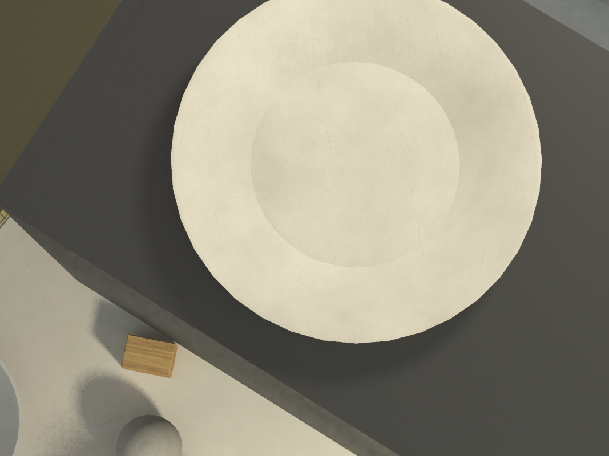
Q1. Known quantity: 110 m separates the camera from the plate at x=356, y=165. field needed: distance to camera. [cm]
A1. It looks closer to 109.1 centimeters, so I'd double-check that 110 m.

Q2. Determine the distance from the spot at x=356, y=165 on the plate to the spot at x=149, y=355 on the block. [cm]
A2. 42.9 centimeters

